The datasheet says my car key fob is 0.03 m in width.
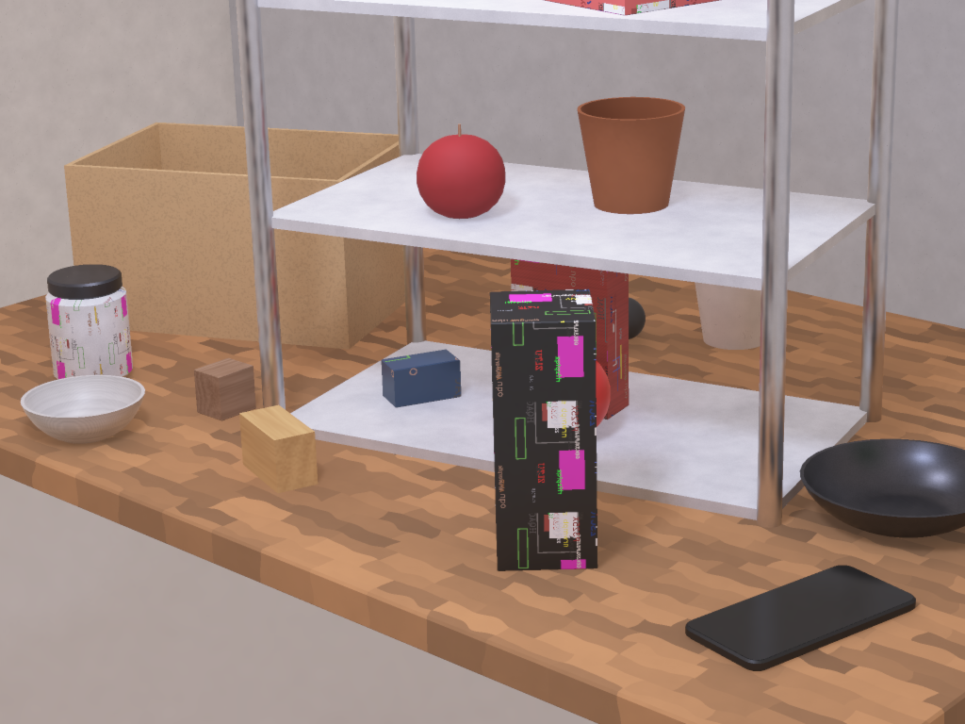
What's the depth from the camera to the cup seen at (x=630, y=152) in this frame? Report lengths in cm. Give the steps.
True size ≈ 7.6 cm
Edges: (585, 155), (677, 155)
Size in the image = 677 - 585 = 92 px
Focal length ≈ 2010 px
Depth = focal length · true size / size in the image = 2010 · 7.6 / 92 = 166.0 cm
